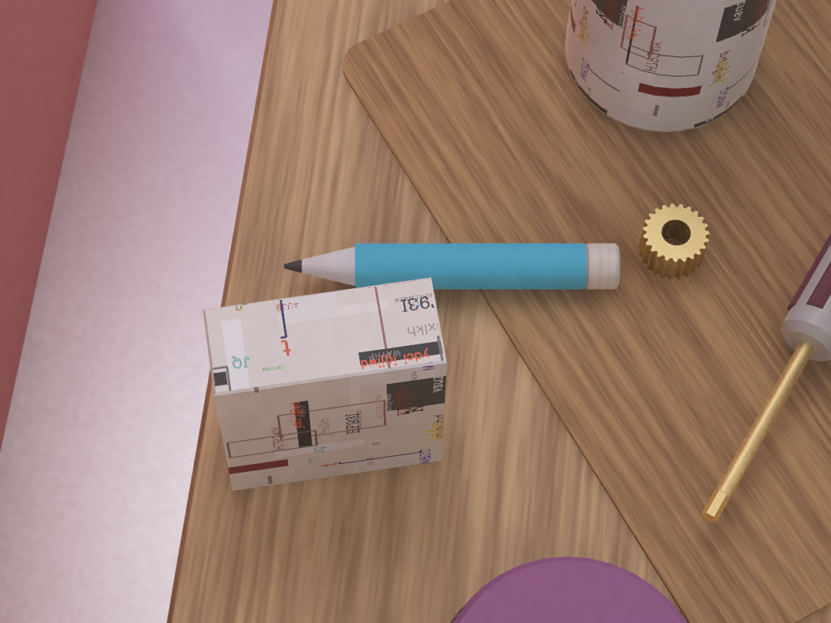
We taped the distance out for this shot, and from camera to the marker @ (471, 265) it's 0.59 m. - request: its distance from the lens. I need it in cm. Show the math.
Distance ≈ 59.0 cm (your figure)
There's nothing to calculate: the depth is 59.0 cm.
